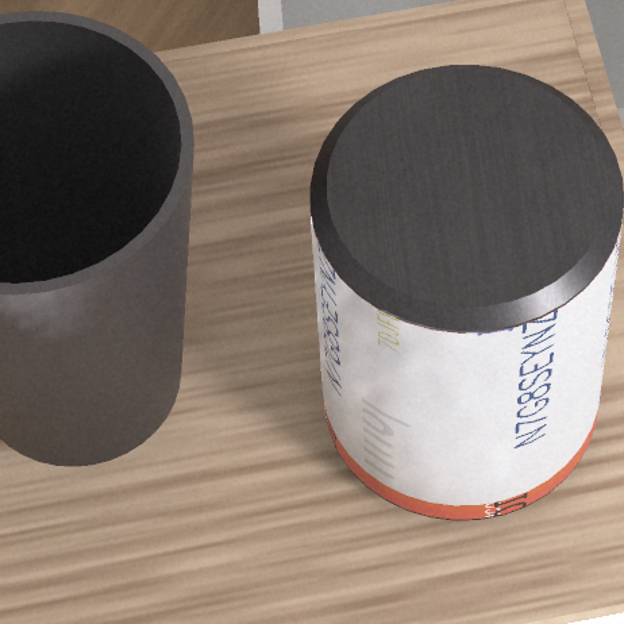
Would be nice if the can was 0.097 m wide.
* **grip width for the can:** 0.071 m.
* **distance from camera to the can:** 0.596 m.
